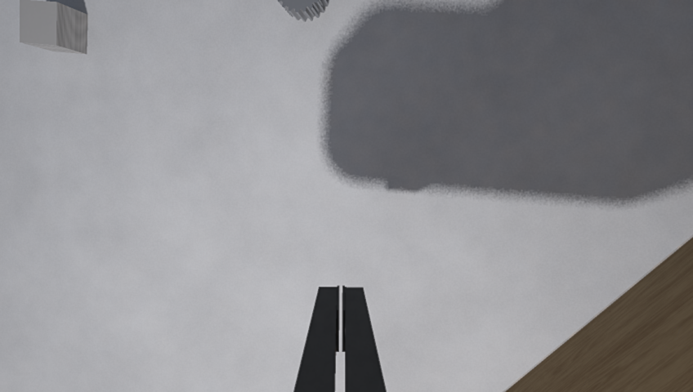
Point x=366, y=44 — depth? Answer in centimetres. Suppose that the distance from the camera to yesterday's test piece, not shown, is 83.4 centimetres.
22.4 centimetres

